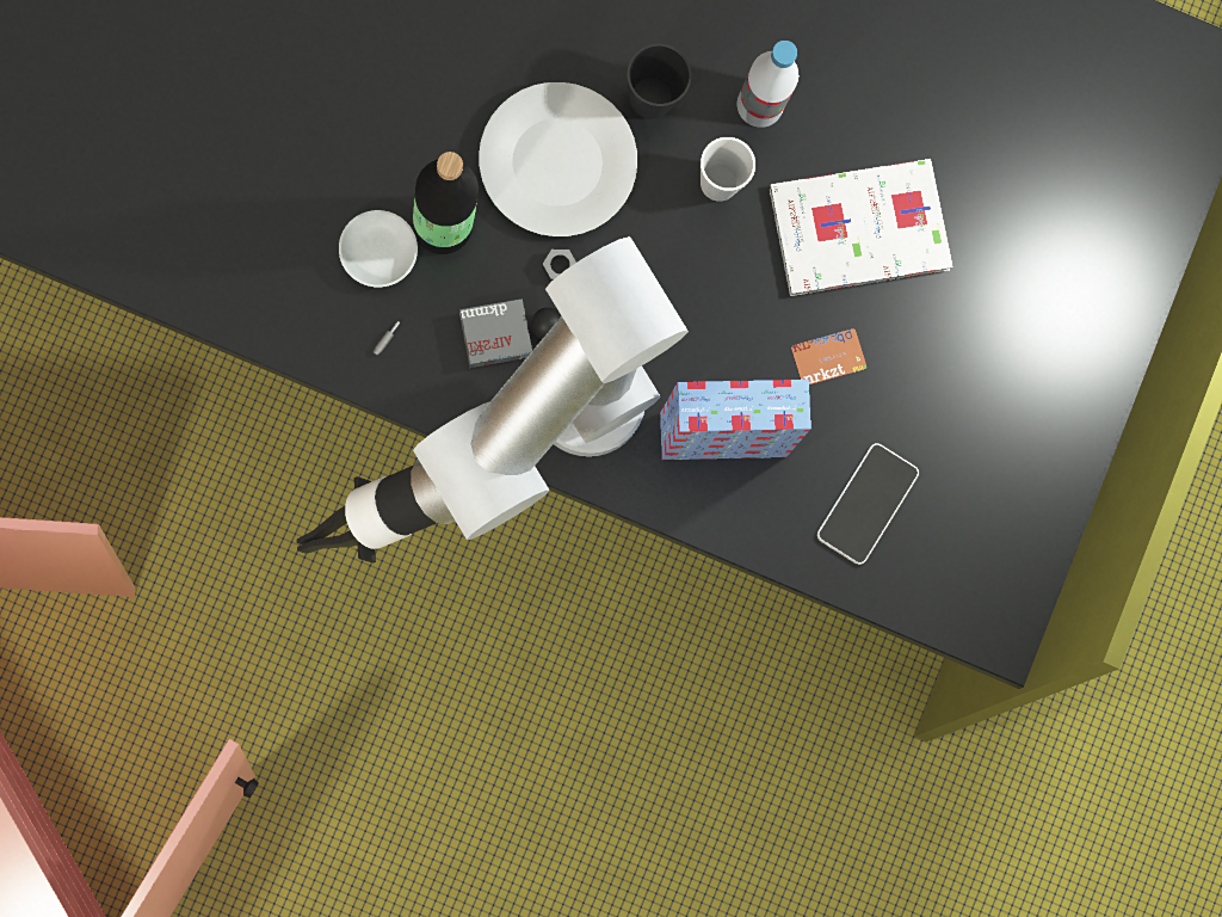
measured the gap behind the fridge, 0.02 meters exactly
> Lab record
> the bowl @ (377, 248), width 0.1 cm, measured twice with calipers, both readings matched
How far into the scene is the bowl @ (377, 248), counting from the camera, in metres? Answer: 3.86 meters
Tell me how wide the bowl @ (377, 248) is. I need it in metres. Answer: That 0.1 cm doesn't fit this picture. I'd estimate 0.1 meters.
